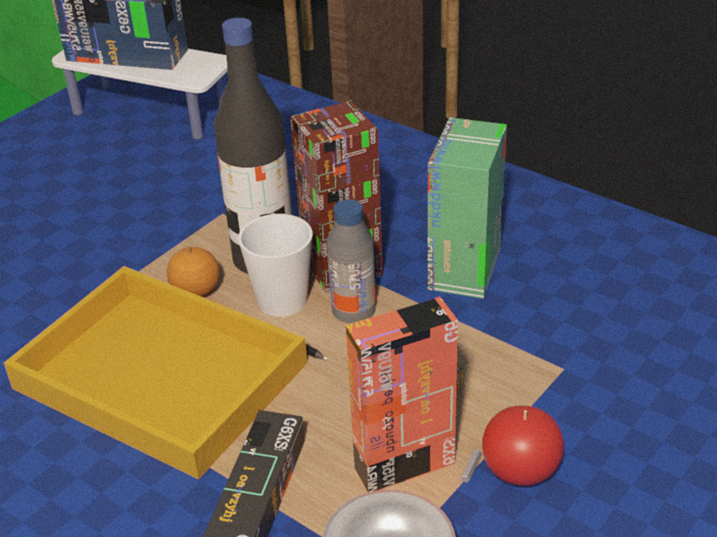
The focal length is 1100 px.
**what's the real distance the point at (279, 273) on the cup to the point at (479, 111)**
1.675 m.

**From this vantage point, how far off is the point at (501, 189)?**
1.253 m.

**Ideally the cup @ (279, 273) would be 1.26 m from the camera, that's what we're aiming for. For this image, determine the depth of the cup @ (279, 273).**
1.19 m.

